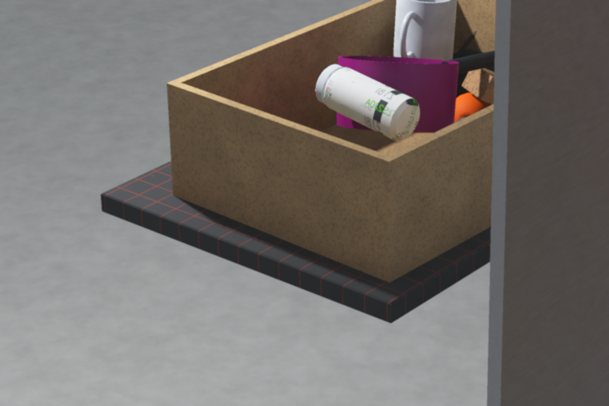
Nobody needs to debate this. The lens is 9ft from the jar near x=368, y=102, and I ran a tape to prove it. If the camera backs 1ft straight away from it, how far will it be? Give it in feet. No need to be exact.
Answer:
10
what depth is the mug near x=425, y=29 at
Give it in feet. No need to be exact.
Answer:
10
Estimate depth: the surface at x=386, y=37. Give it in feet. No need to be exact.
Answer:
10
